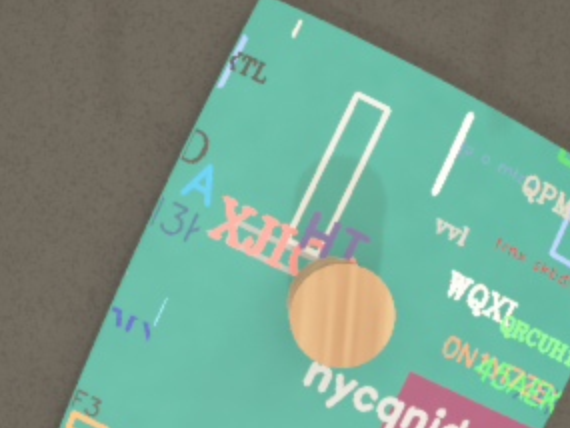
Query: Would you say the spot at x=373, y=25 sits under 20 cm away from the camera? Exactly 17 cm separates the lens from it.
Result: Yep
